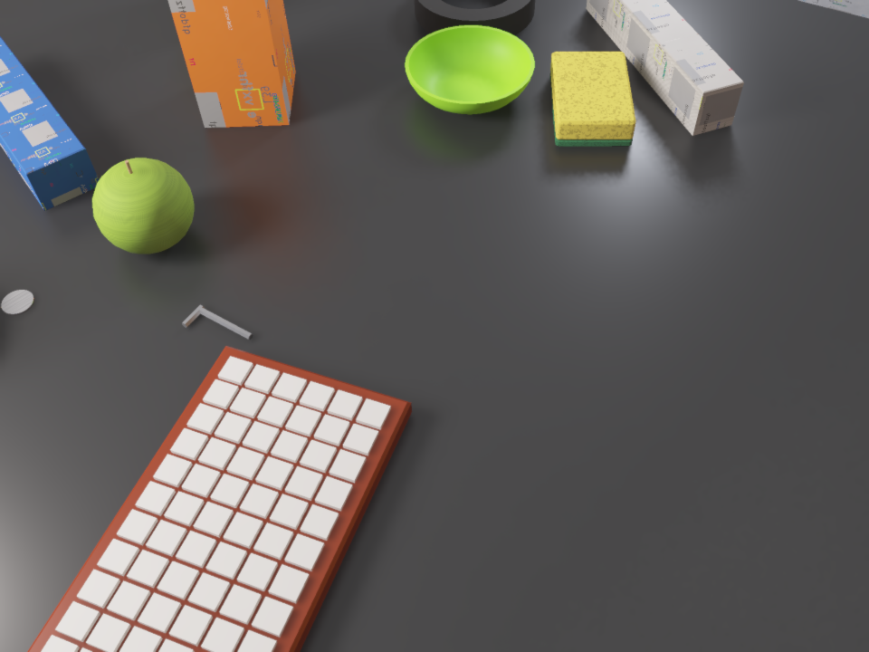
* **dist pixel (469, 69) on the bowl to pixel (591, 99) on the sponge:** 0.12 meters.
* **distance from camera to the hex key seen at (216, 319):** 0.611 meters.
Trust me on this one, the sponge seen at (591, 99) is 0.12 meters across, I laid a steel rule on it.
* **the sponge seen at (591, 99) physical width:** 0.12 meters.
